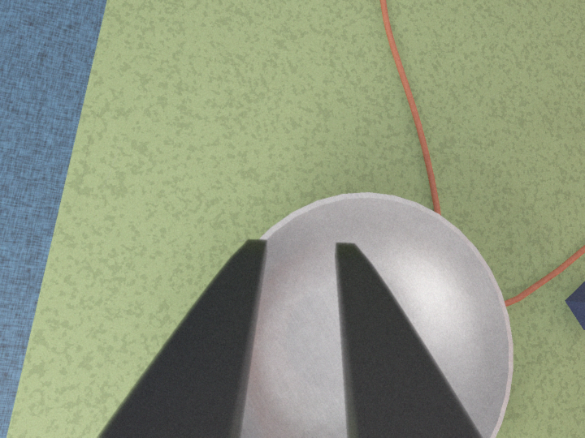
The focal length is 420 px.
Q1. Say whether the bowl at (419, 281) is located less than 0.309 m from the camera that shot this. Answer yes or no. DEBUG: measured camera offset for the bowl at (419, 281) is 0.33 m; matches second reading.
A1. No.

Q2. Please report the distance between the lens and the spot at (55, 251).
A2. 0.29 m.

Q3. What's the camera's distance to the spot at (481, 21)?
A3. 0.405 m.

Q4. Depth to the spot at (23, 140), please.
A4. 0.995 m.

